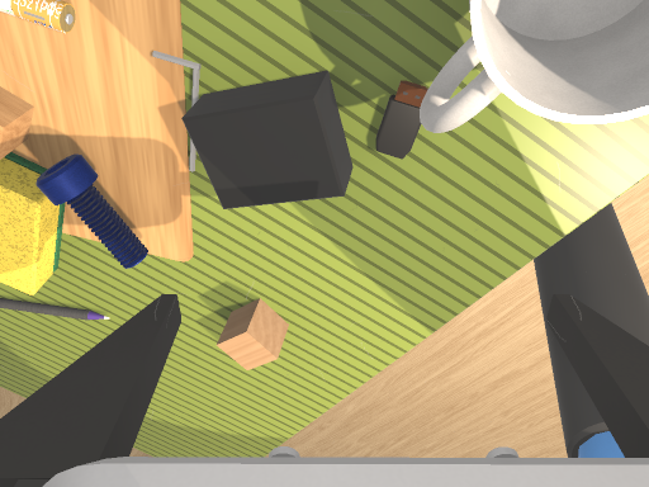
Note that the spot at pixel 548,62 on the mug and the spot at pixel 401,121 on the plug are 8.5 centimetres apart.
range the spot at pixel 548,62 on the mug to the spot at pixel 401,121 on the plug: 8.5 centimetres
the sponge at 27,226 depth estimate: 36.9 centimetres
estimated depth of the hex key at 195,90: 30.8 centimetres
